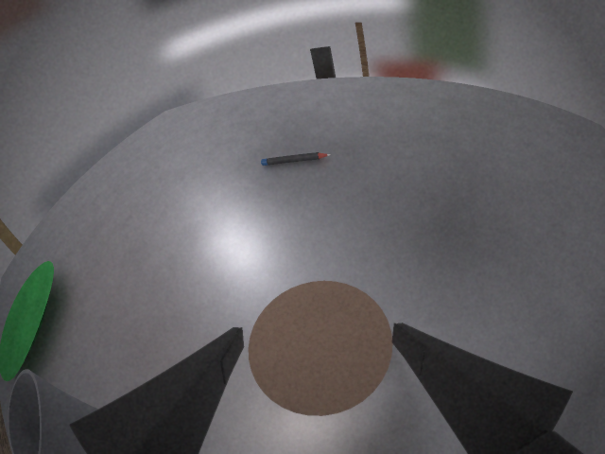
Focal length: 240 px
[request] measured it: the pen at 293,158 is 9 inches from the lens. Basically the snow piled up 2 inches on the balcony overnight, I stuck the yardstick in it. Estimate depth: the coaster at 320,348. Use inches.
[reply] 4 inches
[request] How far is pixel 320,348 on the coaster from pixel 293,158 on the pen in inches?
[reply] 7 inches
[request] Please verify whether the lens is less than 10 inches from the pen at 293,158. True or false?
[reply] true
